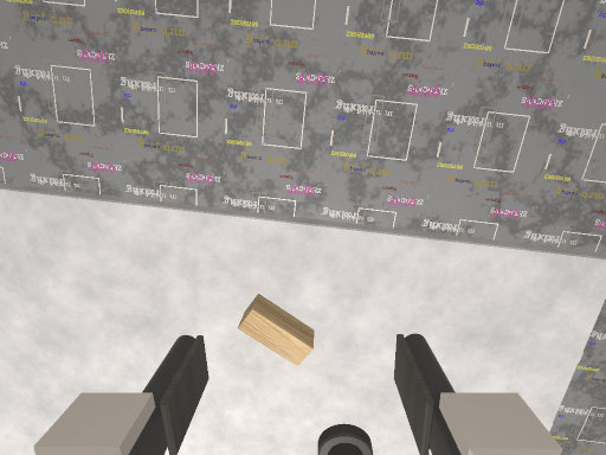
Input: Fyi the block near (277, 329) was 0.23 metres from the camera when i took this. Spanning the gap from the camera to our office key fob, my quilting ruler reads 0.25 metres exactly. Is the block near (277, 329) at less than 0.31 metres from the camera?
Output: yes
